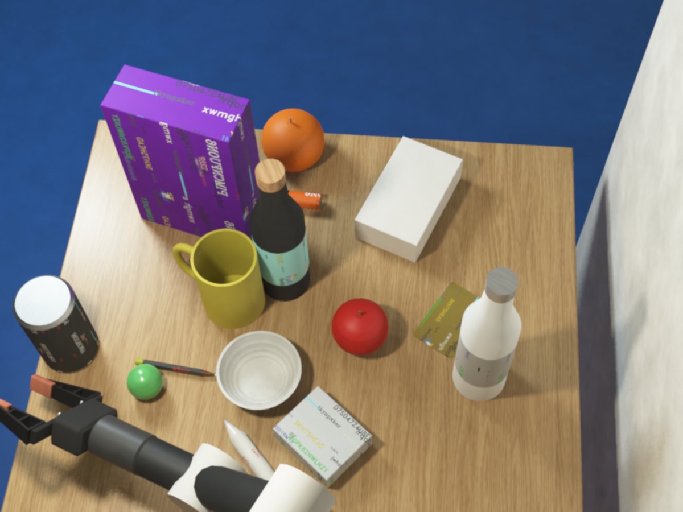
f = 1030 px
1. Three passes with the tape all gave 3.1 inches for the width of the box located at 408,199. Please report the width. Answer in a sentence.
It's 3.1 inches, as stated.
